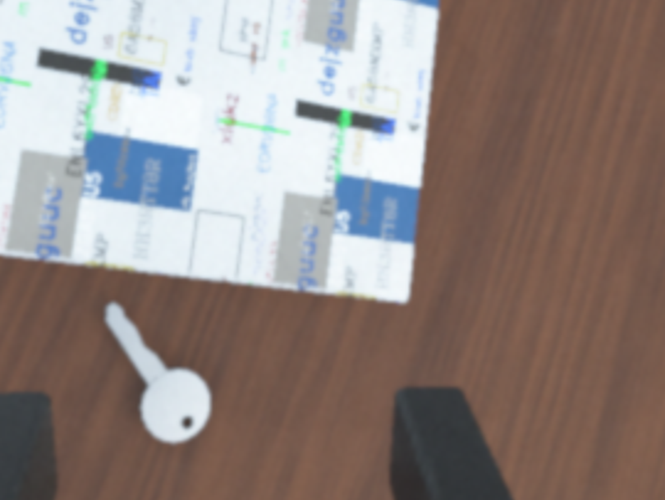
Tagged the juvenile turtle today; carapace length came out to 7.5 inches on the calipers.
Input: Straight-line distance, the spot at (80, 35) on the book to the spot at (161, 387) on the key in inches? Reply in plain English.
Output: Measured in 3D, the distance from the spot at (80, 35) on the book to the spot at (161, 387) on the key is 4.1 inches.
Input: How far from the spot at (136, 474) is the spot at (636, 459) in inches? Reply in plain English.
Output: The Euclidean distance from the spot at (636, 459) to the spot at (136, 474) measures 7.4 inches.
